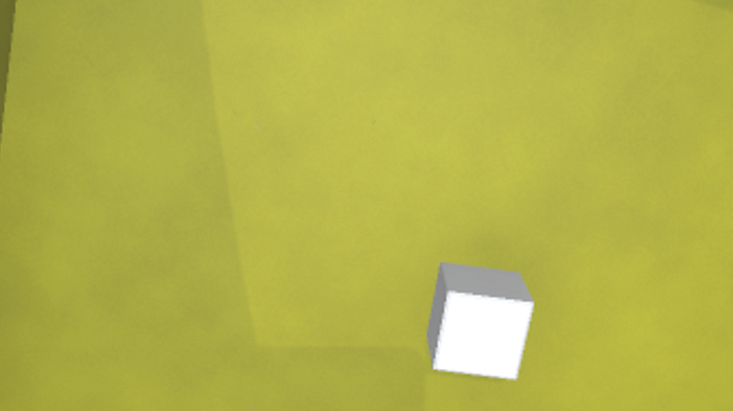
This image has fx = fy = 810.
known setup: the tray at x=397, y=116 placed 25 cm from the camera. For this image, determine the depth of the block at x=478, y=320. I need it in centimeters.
It's 24.1 centimetres away.
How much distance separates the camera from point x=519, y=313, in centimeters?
The depth is 24.1 centimetres.
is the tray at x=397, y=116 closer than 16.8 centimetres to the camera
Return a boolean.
False
